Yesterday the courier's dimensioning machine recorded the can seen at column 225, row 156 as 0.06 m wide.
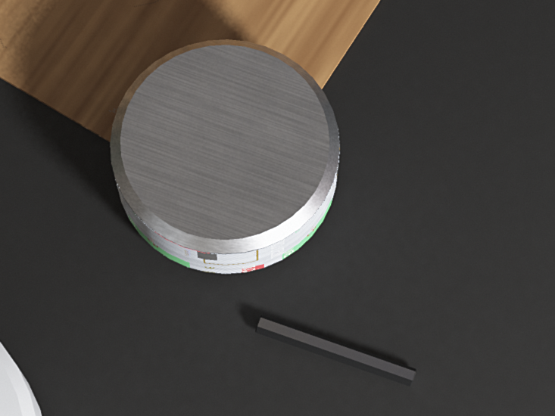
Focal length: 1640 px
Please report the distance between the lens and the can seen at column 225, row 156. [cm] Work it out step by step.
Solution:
True size = 6.0 cm, as given
Endpoints: (116, 183), (337, 128)
Apparent size = √((337 − 116)² + (183 − 128)²) = 228 px
Distance = focal length × true size ÷ apparent size = 1640 × 6.0 ÷ 228 = 43.2 cm
